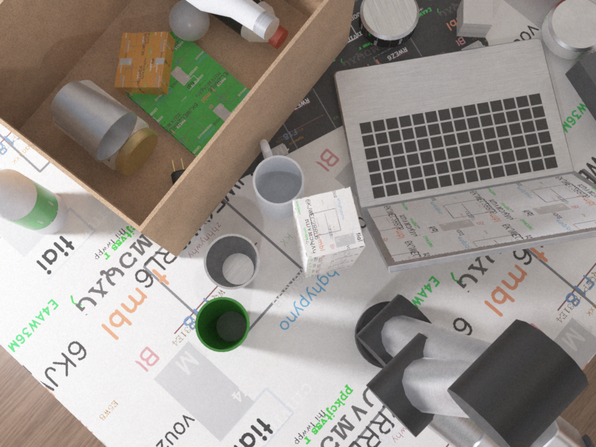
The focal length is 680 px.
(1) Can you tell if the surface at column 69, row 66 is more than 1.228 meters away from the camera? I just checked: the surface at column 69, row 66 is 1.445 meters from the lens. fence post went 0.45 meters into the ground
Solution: Yes.
